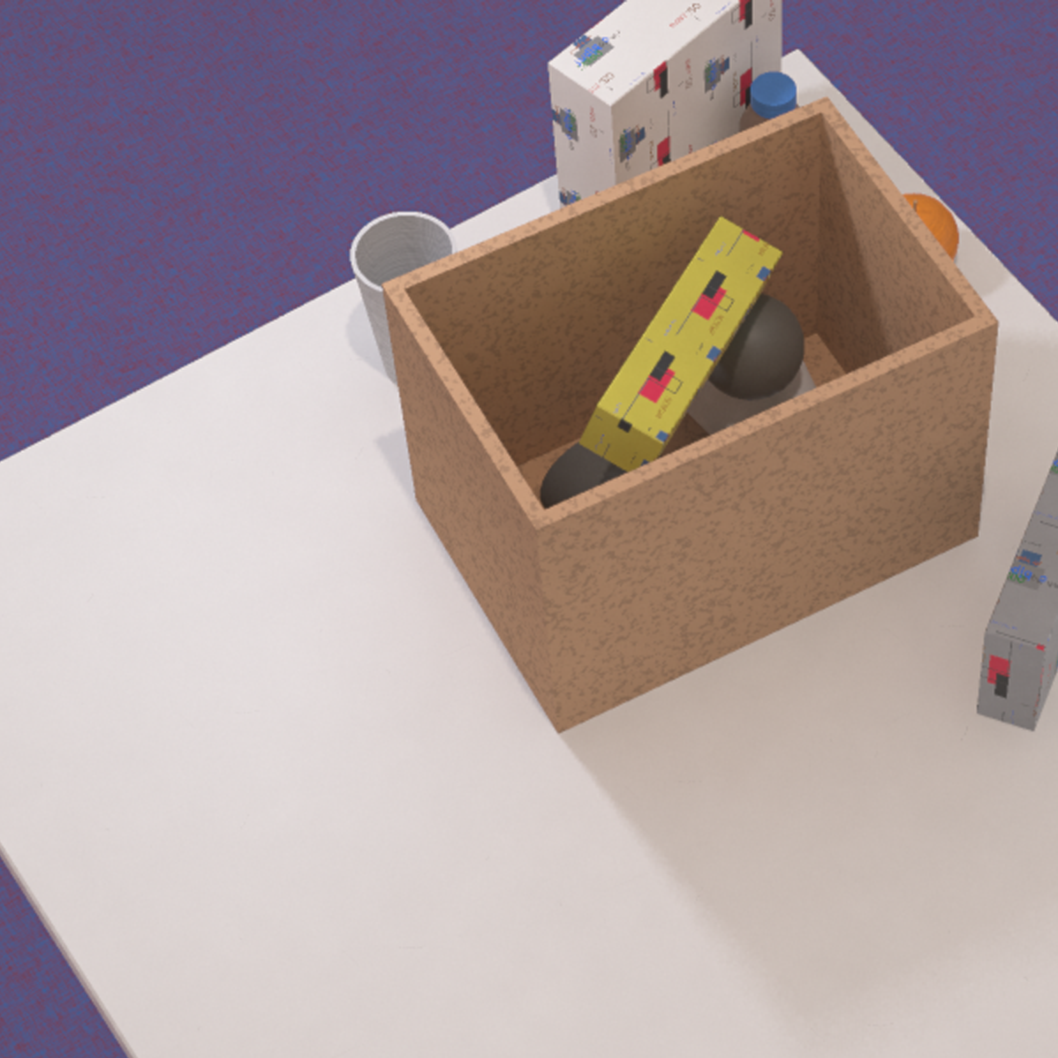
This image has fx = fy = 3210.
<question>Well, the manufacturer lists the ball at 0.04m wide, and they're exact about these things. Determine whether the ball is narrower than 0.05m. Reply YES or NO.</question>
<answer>YES</answer>
